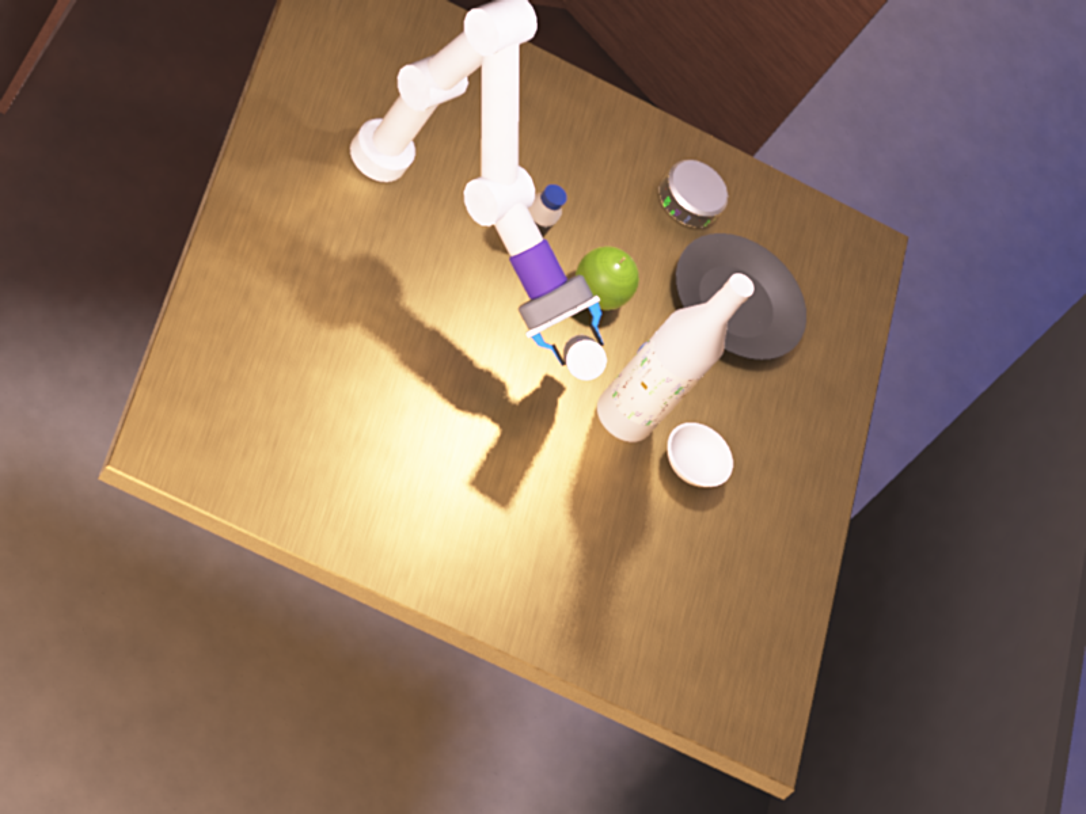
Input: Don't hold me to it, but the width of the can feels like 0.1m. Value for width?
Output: 0.08m
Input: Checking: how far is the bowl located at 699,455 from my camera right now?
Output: 4.5m
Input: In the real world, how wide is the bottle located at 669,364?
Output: 0.08m
